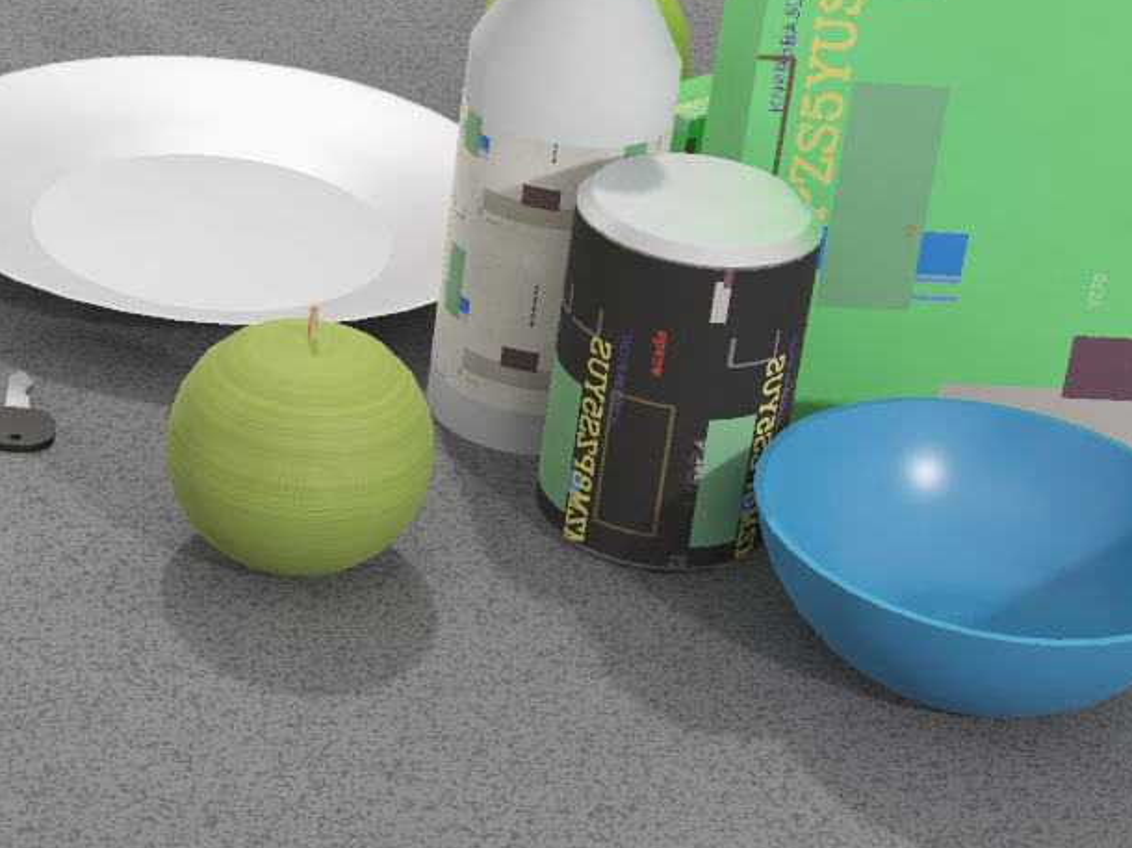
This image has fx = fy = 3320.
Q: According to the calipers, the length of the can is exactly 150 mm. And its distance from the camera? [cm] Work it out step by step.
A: Actual span ~ 15.0 cm (given)
Edges: (648, 572), (707, 157)
Span in the image = sqrt((707 - 648)**2 + (572 - 157)**2) = 419 px
Distance = focal length * actual span / span in the image = 3320 * 15.0 / 419 = 118.9 cm
